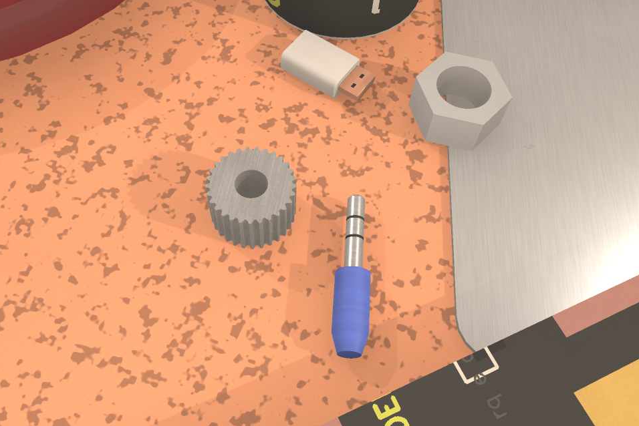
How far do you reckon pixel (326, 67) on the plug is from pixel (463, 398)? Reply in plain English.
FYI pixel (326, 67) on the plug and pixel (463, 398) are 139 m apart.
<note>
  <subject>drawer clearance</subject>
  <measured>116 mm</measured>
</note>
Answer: 139 m can't be right. It looks like about 139 mm.
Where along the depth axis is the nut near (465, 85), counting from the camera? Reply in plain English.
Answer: 254 mm.
